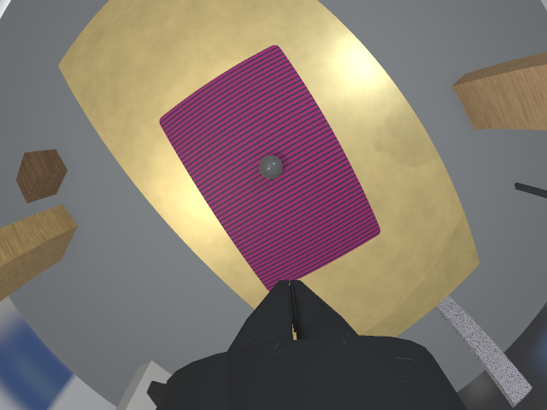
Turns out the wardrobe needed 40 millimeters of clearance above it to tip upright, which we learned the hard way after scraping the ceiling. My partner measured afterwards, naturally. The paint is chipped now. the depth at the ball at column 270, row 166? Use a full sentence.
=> The ball at column 270, row 166 has a depth from the camera of 371 millimeters.
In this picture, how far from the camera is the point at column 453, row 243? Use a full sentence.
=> The camera is separated from the point at column 453, row 243 by 444 millimeters.
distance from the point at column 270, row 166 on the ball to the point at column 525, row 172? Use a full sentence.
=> The direct distance between the point at column 270, row 166 on the ball and the point at column 525, row 172 works out to 2370 millimeters.
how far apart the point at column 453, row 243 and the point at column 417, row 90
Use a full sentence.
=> As the crow flies, the point at column 453, row 243 to the point at column 417, row 90 is 1060 millimeters.
